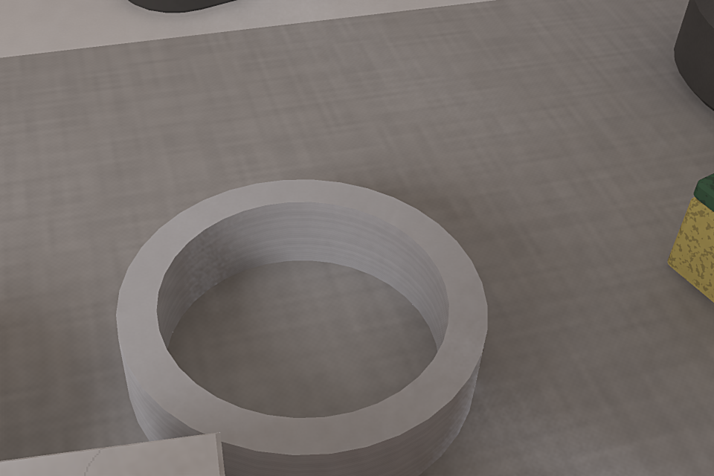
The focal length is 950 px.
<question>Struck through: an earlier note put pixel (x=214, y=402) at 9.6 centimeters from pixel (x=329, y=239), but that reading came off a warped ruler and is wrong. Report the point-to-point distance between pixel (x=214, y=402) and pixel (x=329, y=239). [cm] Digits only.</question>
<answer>7.8</answer>
